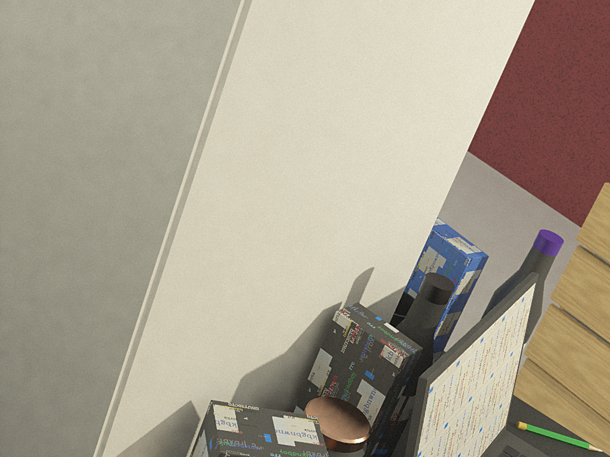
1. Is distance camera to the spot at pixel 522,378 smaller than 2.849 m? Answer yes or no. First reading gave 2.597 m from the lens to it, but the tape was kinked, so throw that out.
yes
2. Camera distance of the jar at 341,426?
0.924 m
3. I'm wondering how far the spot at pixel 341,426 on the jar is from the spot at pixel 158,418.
0.172 m
